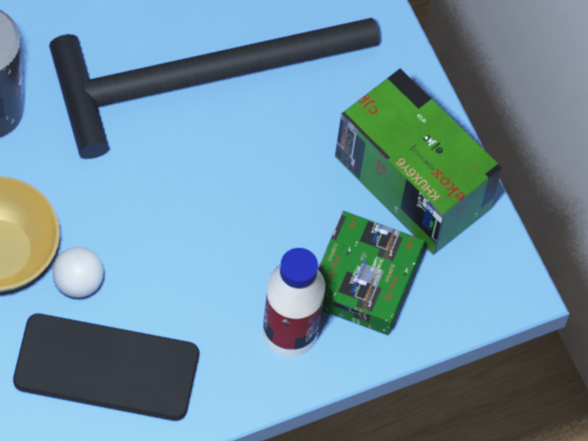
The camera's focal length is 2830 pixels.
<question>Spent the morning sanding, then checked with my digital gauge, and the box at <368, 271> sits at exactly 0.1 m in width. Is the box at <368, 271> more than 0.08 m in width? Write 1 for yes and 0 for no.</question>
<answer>1</answer>
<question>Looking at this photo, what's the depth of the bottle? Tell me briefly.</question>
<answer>That's 3.03 m.</answer>
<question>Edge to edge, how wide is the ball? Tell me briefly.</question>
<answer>0.06 m wide.</answer>
